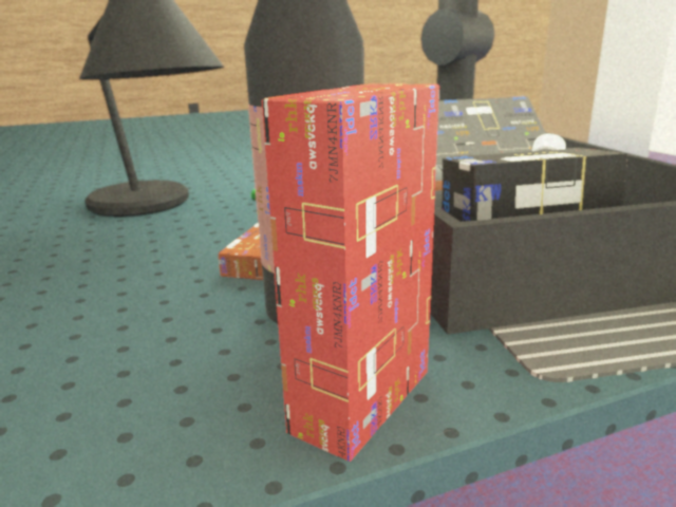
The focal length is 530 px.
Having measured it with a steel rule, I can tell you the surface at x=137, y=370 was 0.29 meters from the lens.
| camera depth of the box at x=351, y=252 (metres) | 0.19 |
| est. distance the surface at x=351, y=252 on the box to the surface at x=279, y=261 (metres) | 0.03 |
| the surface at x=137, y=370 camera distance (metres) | 0.29 |
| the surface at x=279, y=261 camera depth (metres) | 0.21 |
